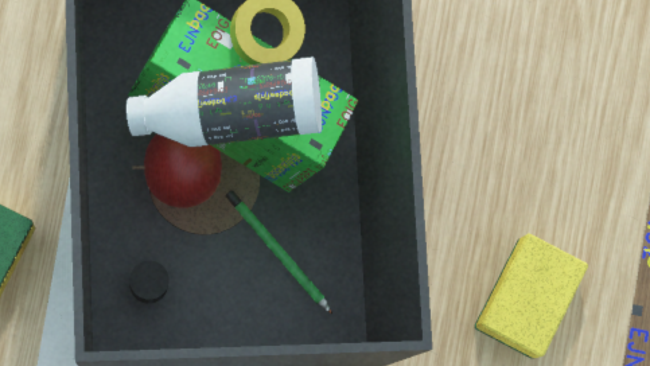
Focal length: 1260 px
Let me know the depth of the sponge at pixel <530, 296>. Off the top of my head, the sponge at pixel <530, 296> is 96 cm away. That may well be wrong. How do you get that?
Physical span ≈ 6.5 cm
Edge pixels: (498, 280), (565, 313)
Apparent span = √((565 - 498)² + (313 - 280)²) = 75 px
Distance = focal length · physical span / apparent span = 1260 · 6.5 / 75 = 109.2 cm
